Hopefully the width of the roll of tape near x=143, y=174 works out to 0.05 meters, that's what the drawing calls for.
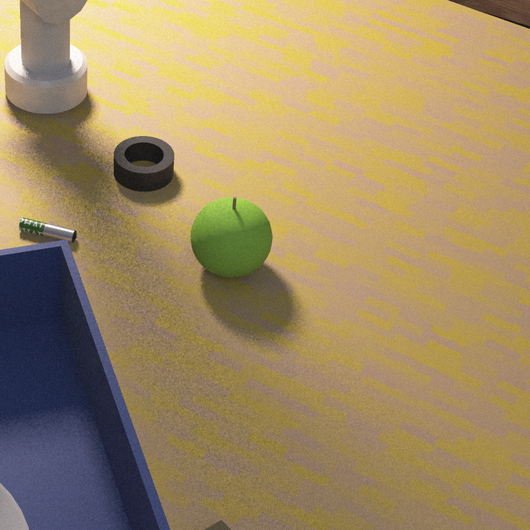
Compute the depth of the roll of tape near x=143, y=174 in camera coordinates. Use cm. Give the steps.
Real size ≈ 4.8 cm
Edge pixels: (113, 164), (173, 164)
Size in the image = 173 - 113 = 60 px
Focal length ≈ 1550 px
Depth = focal length × real size / size in the image = 1550 × 4.8 / 60 = 124.0 cm
